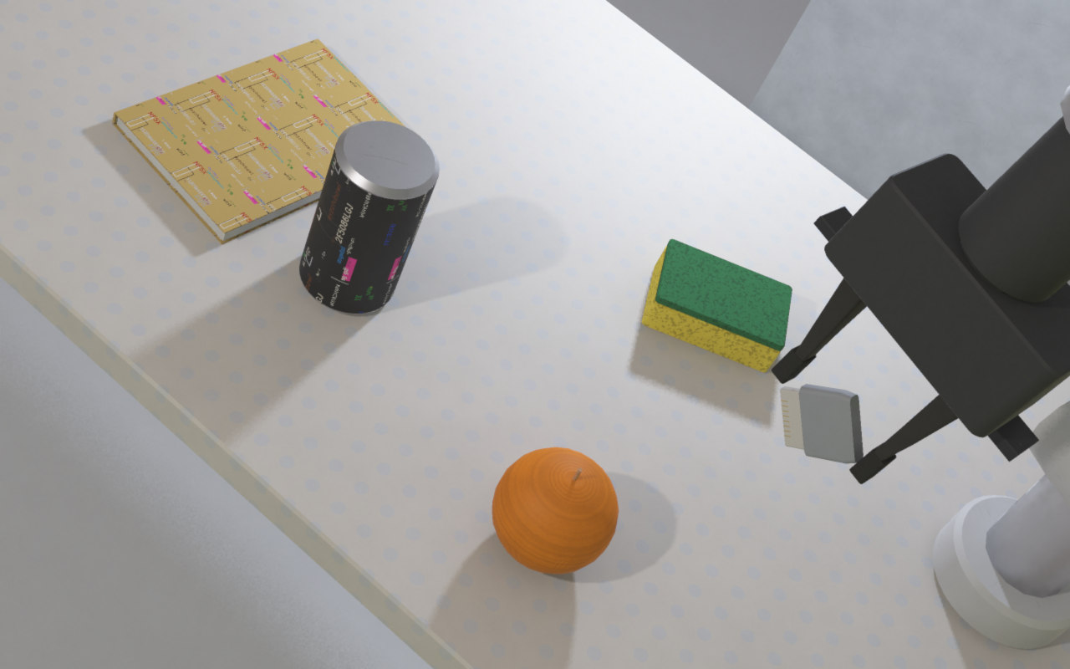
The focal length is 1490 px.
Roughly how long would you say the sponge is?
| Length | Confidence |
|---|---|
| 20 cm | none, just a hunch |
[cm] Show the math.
Distance ~ 106.6 cm
Edges: (651, 279), (786, 333)
Size in the image = sqrt((786 - 651)**2 + (333 - 279)**2) = 145 px
True size = distance * size in the image / focal length = 106.6 * 145 / 1490 = 10.4 cm
